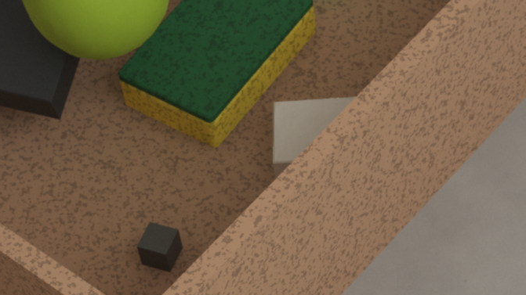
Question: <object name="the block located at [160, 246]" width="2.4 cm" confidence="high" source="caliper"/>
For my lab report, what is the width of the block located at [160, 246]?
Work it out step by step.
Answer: True span: about 2.4 cm (given)
No estimate is needed, so the answer is 2.4 cm.
